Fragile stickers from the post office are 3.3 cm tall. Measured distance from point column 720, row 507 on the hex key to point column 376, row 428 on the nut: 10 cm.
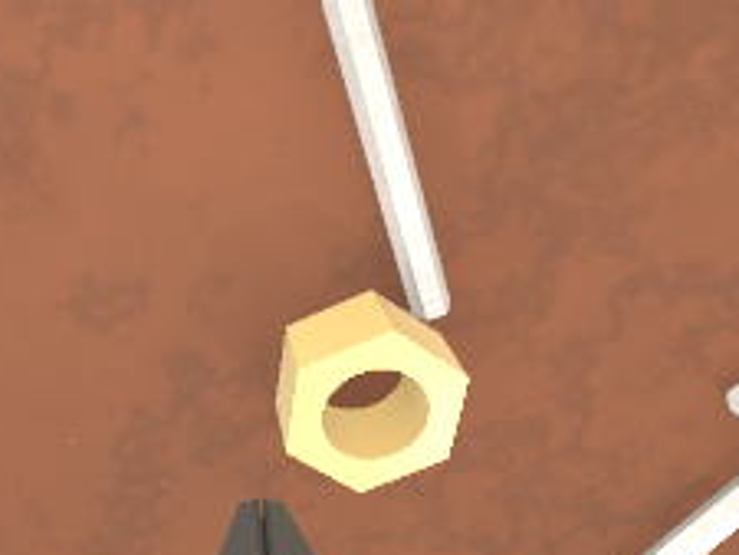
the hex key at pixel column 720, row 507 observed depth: 22 cm
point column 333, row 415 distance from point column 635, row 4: 10.6 cm
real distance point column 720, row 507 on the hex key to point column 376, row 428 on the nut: 10 cm
